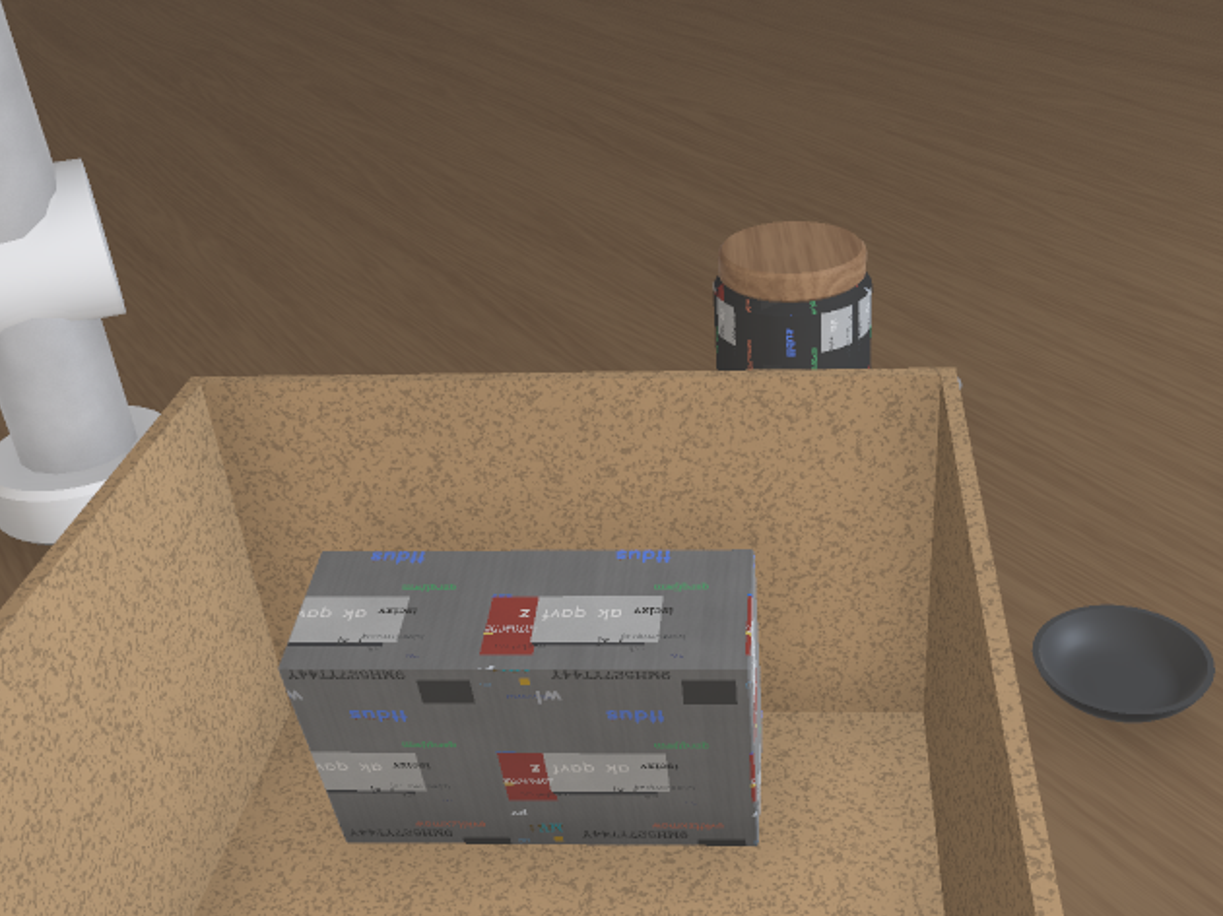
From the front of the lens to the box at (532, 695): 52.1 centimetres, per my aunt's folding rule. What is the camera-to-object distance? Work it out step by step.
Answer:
Depth = 52.1 cm, as given
Answer: 52.1 cm
